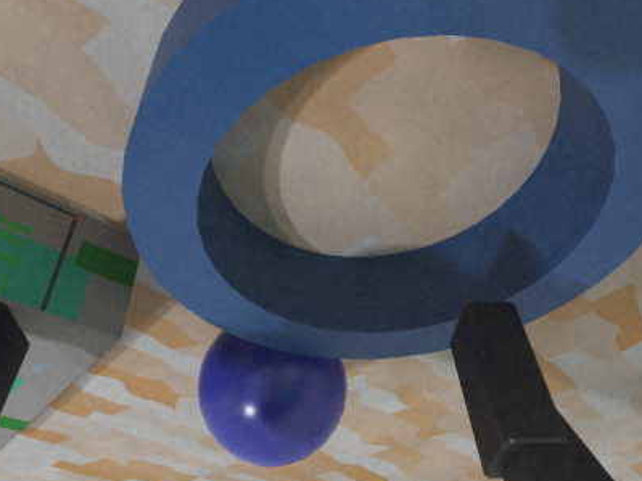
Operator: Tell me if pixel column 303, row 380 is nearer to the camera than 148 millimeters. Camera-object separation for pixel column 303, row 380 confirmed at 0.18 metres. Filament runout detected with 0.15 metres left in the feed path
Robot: Nope.
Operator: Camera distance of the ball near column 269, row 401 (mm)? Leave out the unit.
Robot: 176
